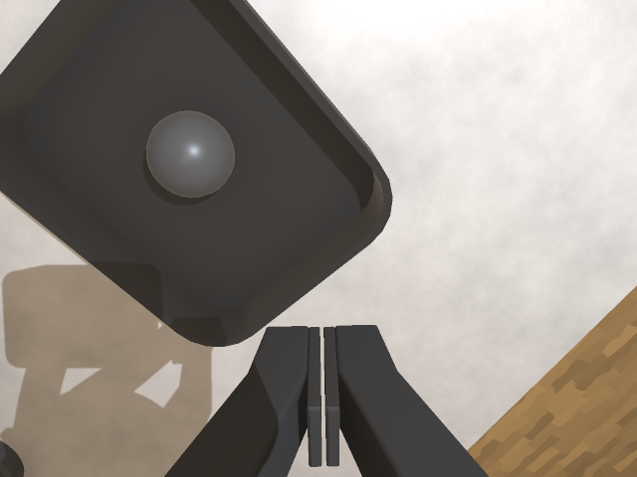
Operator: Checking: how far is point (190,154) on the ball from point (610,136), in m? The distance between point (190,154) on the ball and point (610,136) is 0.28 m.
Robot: 0.28 meters
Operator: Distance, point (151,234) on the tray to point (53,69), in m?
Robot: 0.12 meters
